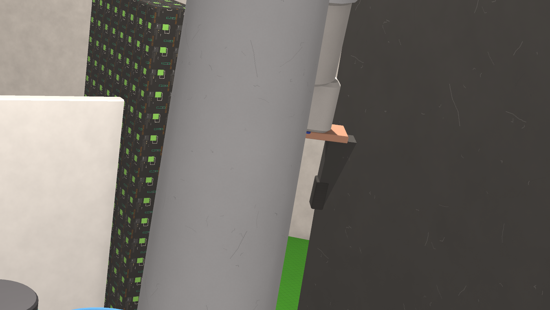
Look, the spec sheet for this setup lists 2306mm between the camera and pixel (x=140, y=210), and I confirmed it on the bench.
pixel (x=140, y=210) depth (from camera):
2306mm
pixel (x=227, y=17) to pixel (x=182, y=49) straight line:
33mm
